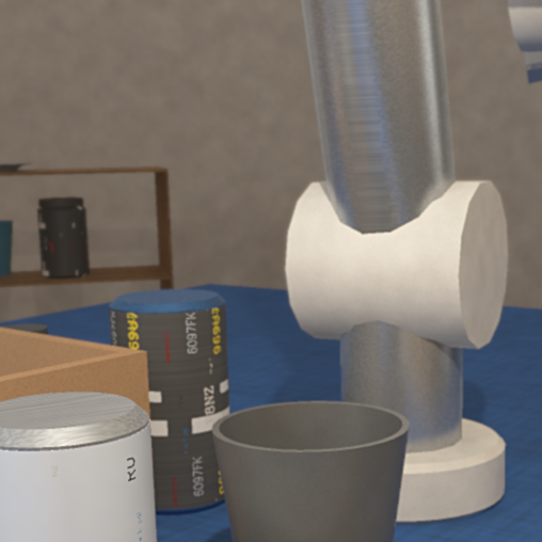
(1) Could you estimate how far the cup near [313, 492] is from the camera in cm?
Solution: The cup near [313, 492] sits about 43.3cm away.
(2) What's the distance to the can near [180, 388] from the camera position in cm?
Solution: Close to 61.8cm.
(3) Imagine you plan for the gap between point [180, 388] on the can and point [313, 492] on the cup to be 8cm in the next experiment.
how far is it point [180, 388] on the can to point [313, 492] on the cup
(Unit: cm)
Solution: roughly 19.8cm
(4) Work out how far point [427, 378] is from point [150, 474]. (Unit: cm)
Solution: Approximately 31.1cm.
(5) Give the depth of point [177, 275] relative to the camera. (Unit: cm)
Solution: Approximately 352.1cm.
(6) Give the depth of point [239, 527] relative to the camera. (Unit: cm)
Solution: 45.6cm, roughly.
